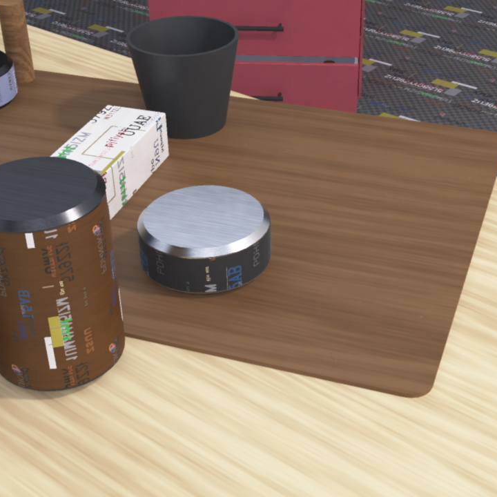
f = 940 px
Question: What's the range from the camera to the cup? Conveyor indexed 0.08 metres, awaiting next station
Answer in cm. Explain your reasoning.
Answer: Actual span ≈ 7.5 cm
Opposite edges: (137, 77), (232, 77)
Apparent span = 232 - 137 = 95 px
Distance = focal length * actual span / apparent span = 940 * 7.5 / 95 = 74.2 cm
